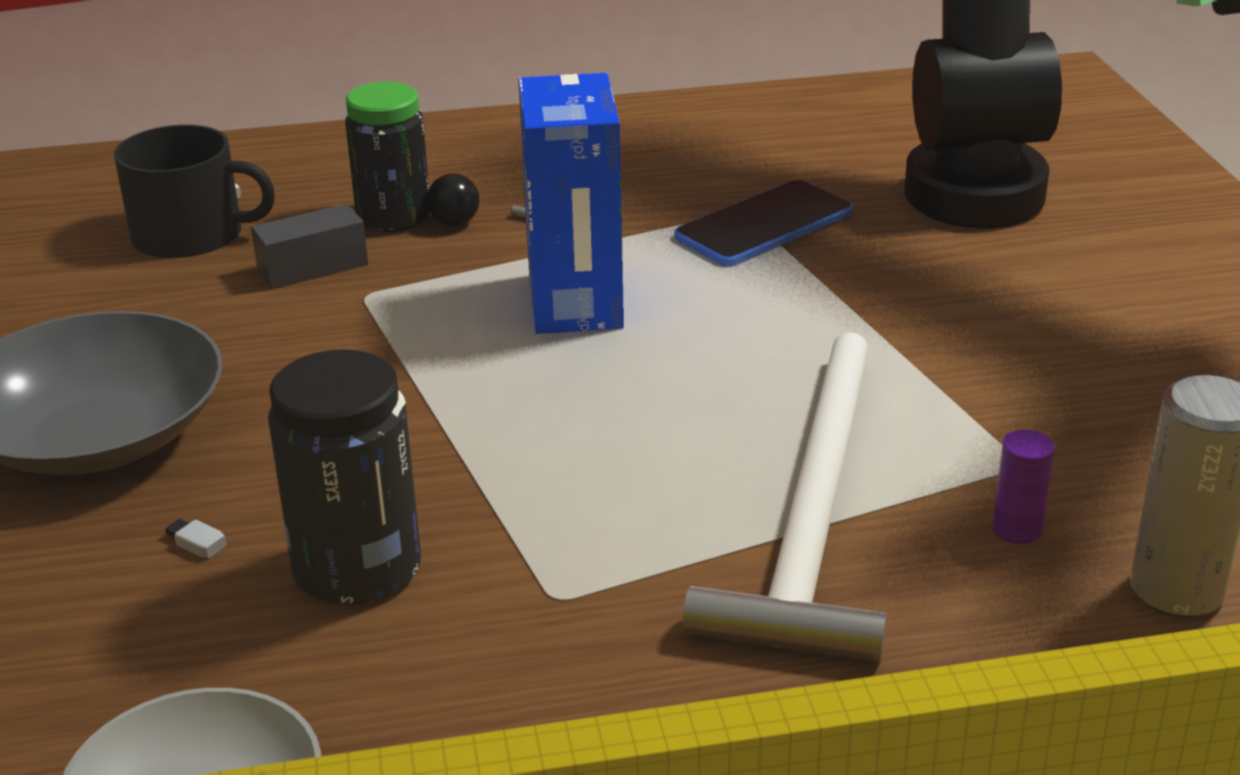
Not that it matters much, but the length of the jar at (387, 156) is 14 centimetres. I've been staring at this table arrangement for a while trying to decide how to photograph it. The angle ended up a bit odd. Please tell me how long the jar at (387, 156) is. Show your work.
True span = 14.0 cm (your figure)
No estimate is needed, so the answer is 14.0 cm.
